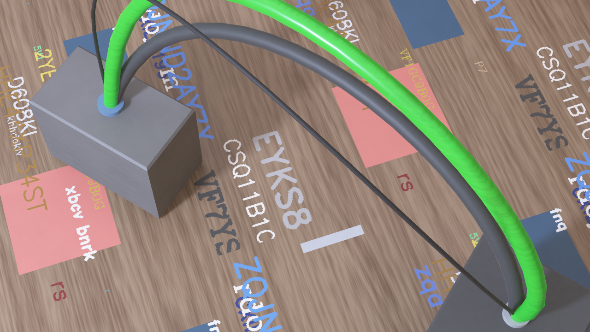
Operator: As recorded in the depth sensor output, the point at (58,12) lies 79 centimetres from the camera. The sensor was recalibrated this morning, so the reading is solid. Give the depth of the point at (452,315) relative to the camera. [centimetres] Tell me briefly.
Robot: 56.9 centimetres.
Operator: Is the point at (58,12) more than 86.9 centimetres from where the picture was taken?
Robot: Nope.
